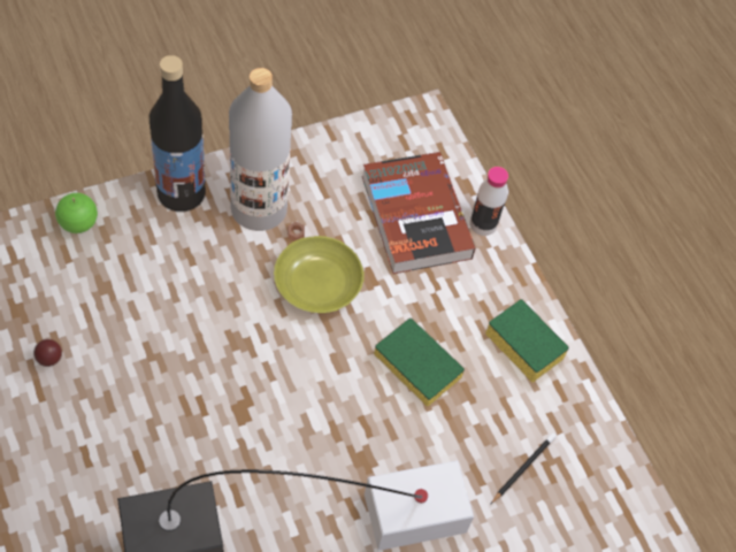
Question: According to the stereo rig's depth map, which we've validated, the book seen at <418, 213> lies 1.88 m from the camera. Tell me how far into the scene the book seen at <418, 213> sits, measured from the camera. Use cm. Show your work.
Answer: Distance ≈ 188.0 cm, as given
So the depth is 188.0 cm.
